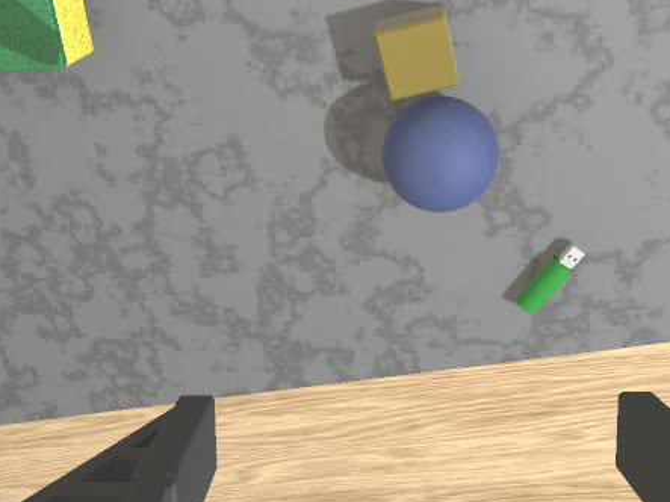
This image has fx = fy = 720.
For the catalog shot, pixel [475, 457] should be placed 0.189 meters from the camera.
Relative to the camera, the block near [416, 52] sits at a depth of 0.322 meters.
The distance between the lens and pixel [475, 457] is 1.422 meters.
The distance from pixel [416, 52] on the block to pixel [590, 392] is 1.133 meters.
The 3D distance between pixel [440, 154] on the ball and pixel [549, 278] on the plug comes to 0.115 meters.
